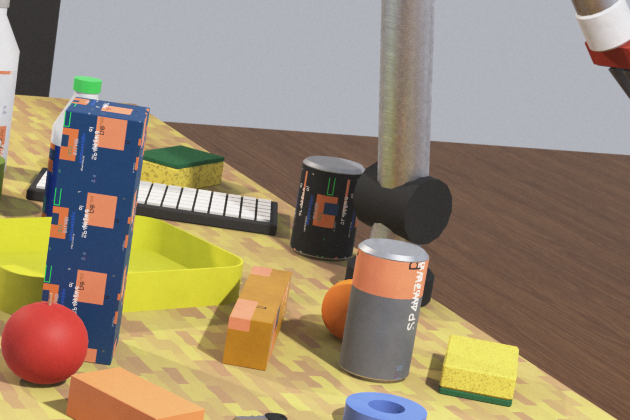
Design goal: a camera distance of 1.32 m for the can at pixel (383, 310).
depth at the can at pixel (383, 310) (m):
1.56
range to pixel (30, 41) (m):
3.45
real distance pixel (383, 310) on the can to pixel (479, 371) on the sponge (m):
0.1
